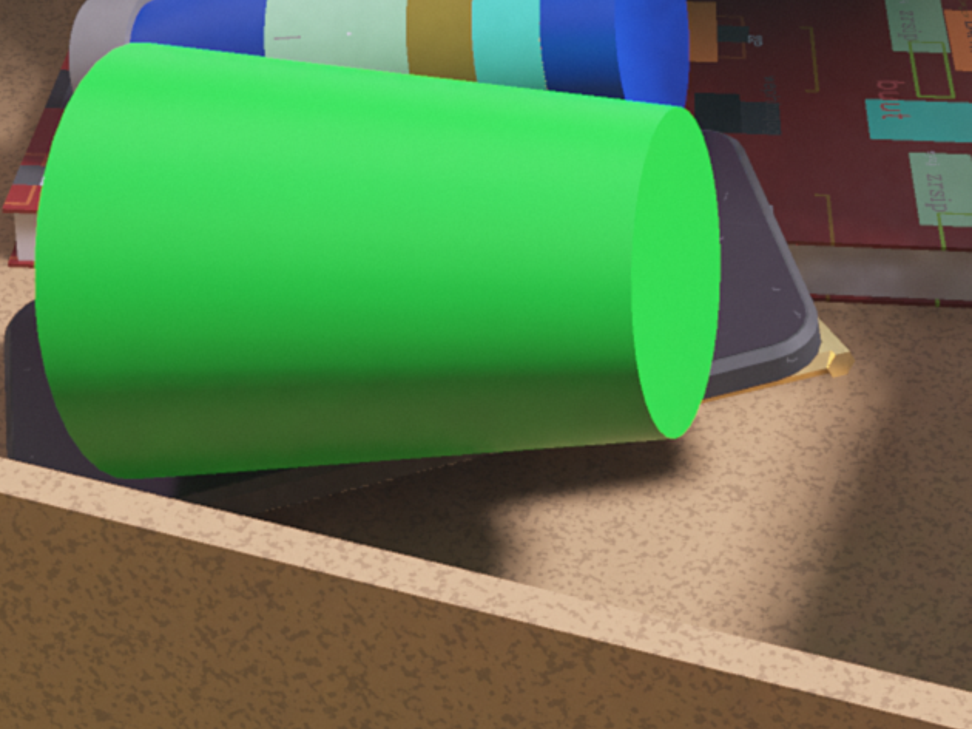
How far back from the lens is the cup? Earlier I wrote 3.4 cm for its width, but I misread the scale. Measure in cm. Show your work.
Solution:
True span ≈ 6.3 cm
Opposite edges: (376, 71), (376, 459)
Span in the image = 459 − 71 = 388 px
Focal length ≈ 2640 px
Distance from the camera = focal length × true span ÷ span in the image = 2640 × 6.3 ÷ 388 = 42.9 cm
